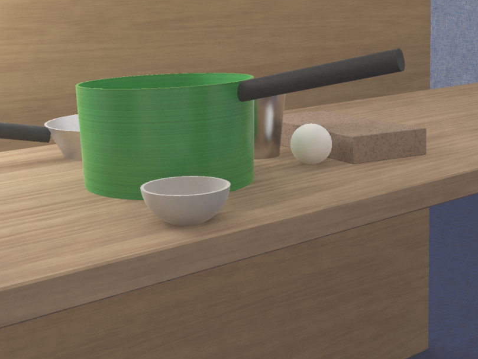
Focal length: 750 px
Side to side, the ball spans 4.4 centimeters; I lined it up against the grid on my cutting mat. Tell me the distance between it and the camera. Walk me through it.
True size ≈ 4.4 cm, as given
Edges: (290, 144), (331, 144)
Size in the image = 331 − 290 = 41 px
Depth = focal length × true size ÷ size in the image = 750 × 4.4 ÷ 41 = 80.5 cm
